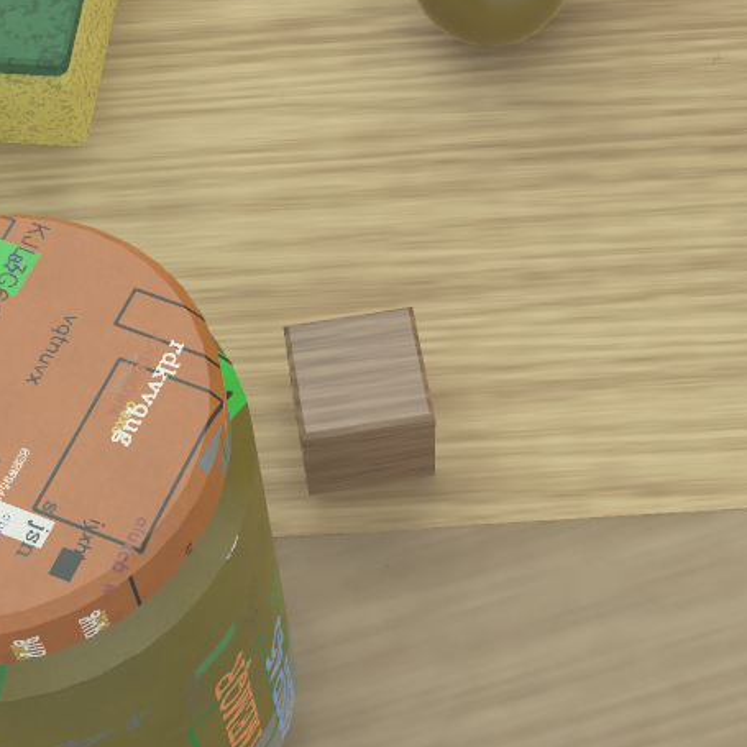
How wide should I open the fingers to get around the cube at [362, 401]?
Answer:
approximately 29 mm
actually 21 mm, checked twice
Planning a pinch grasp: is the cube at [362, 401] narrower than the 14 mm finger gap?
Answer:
no
